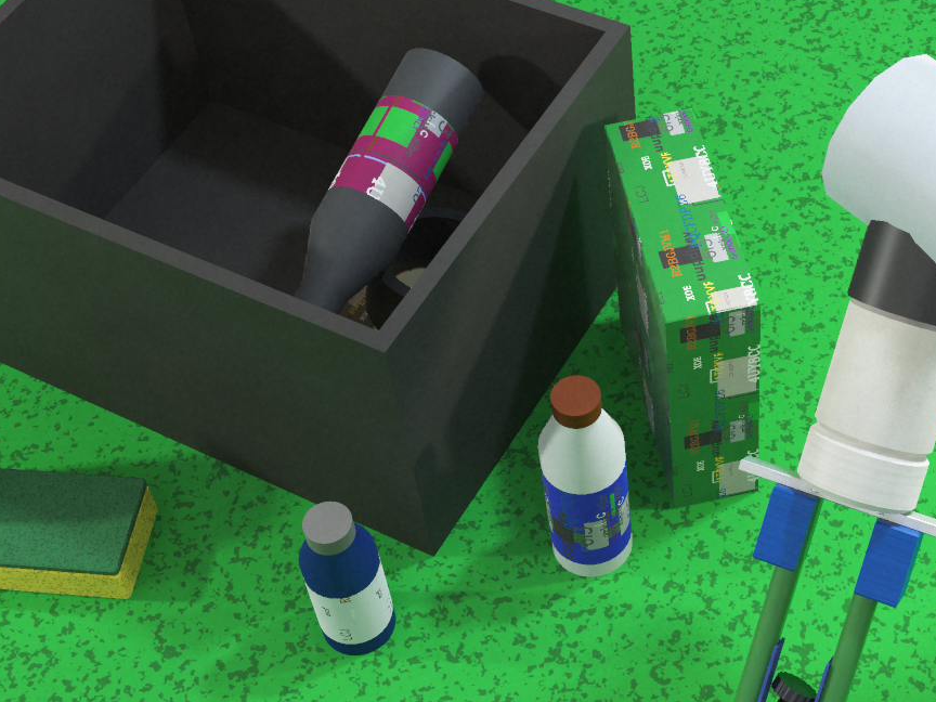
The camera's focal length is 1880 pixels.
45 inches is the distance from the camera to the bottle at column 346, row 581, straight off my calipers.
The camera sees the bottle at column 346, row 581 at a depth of 45 inches.
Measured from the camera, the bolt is 39 inches away.
